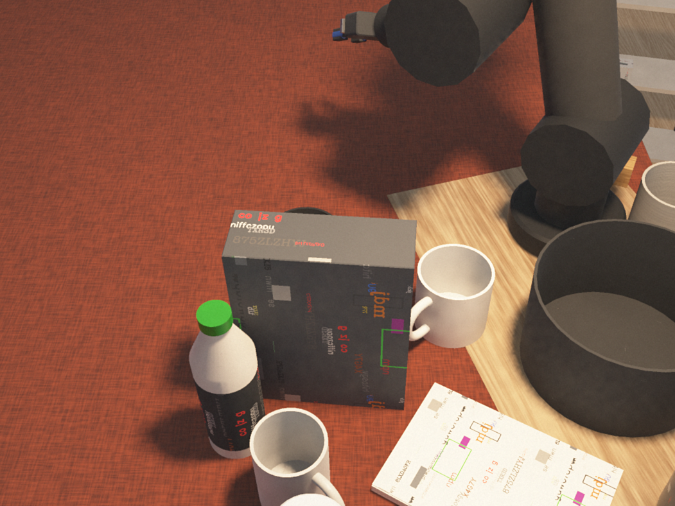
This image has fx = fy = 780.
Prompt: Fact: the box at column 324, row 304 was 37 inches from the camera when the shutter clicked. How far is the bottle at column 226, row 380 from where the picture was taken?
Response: 36 inches

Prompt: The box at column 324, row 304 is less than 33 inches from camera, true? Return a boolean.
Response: false

